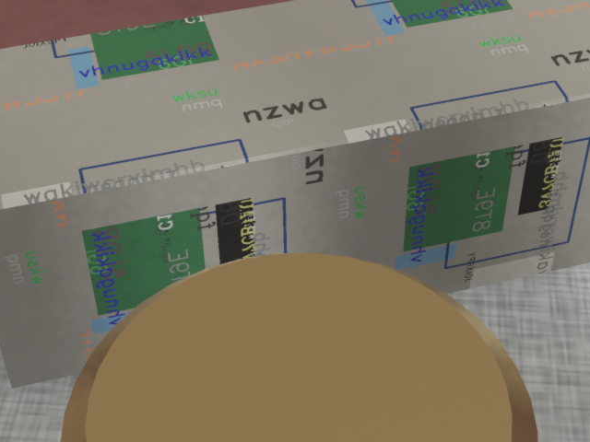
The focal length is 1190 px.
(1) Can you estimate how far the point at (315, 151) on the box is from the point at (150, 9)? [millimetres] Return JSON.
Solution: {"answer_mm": 1695}
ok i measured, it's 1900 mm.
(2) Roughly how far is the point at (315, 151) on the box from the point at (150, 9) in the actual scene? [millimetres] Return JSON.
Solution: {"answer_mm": 1900}
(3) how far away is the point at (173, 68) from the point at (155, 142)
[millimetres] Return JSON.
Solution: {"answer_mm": 33}
